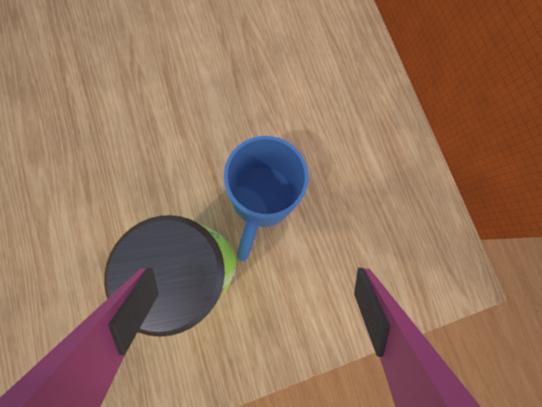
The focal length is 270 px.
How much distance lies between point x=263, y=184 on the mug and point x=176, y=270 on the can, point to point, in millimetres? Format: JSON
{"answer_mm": 146}

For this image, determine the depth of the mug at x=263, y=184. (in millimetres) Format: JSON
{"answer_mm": 286}

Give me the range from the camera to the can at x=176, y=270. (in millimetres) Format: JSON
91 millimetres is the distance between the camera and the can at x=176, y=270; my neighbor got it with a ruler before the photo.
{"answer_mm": 91}

